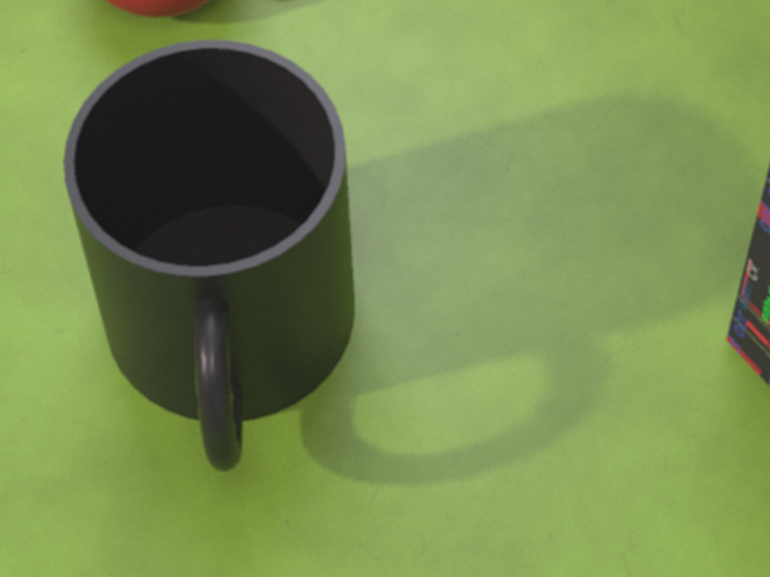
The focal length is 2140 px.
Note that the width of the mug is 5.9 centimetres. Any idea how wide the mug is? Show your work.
Actual size = 5.9 cm (given)
So the width is 5.9 cm.
